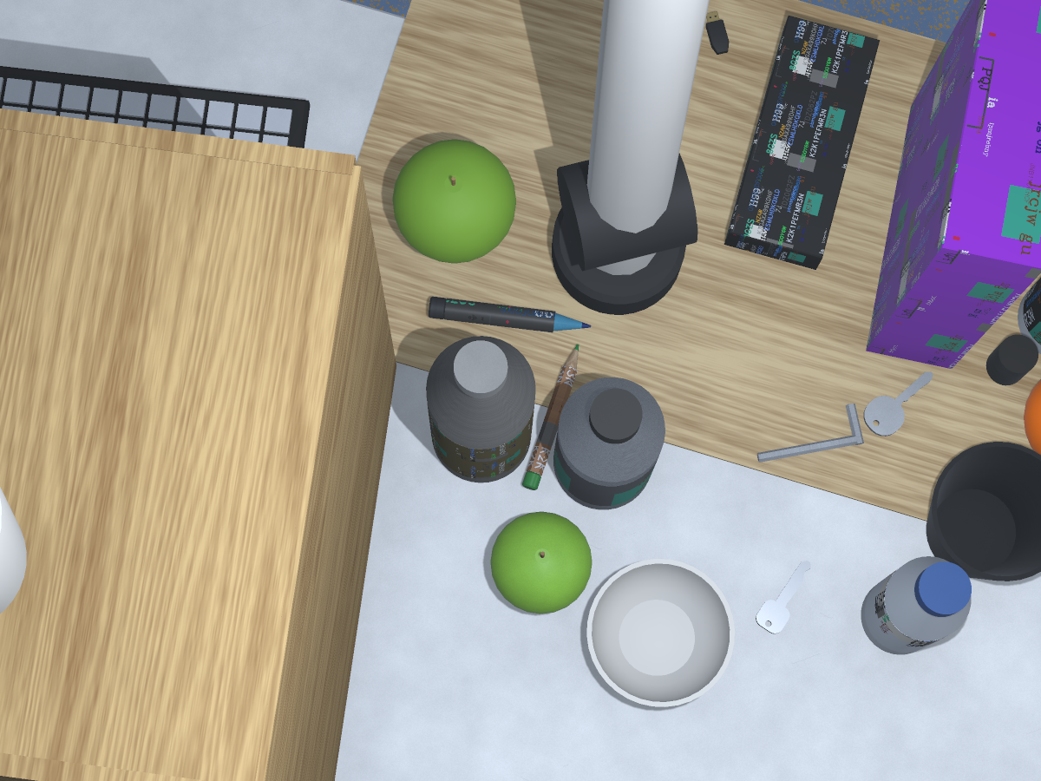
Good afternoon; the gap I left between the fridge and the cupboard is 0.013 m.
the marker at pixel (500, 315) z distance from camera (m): 1.37
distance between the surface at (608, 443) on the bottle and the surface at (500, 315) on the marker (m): 0.17
